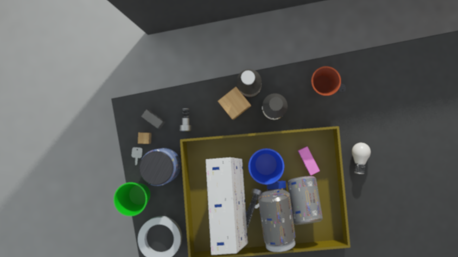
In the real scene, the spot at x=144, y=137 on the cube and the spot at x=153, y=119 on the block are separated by 0.06 metres, point to point.
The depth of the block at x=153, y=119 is 1.31 metres.
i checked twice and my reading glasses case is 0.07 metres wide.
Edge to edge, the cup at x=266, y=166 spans 0.09 metres.
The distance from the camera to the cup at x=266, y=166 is 1.33 metres.
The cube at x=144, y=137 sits 1.32 metres from the camera.
